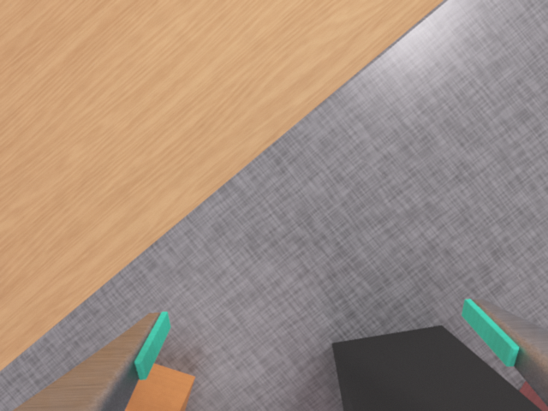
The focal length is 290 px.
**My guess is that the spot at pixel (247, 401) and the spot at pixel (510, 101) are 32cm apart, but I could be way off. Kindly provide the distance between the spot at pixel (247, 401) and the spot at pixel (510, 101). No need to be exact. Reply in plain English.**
It comes to 25cm.

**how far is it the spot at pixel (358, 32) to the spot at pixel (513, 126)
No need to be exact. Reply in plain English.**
Somewhere around 91cm.

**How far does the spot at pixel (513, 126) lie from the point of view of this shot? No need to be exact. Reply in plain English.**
It's about 18cm away.

